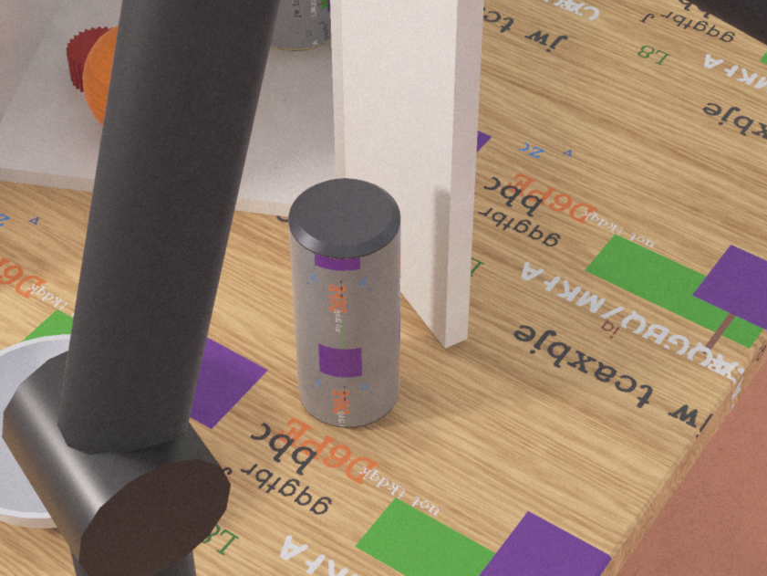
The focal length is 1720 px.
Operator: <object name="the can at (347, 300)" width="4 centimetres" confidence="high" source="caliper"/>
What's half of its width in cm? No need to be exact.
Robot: That comes to 2 centimetres.
